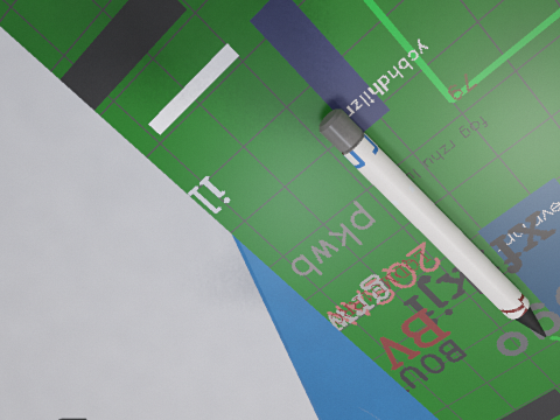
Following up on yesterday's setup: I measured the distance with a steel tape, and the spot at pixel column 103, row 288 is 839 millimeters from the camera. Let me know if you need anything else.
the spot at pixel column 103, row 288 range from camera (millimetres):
839
